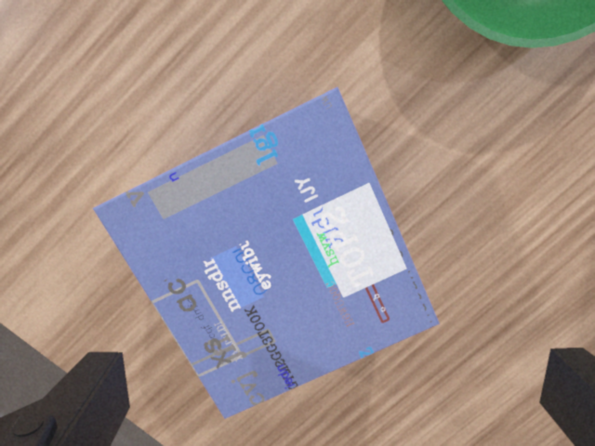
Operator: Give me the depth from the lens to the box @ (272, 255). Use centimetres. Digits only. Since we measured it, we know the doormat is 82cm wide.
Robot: 12.9
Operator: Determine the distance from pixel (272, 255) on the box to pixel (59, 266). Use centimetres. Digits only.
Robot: 13.1
